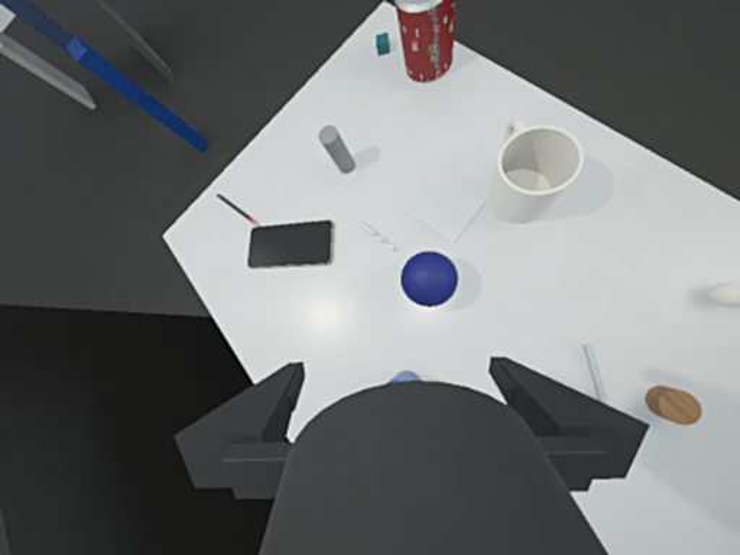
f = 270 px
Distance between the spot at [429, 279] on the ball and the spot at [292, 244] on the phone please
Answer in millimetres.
237 mm
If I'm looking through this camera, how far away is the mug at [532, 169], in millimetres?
358 mm
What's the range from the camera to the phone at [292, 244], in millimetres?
434 mm
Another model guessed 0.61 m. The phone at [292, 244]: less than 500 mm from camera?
yes
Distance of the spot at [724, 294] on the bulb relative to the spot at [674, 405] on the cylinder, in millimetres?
122 mm
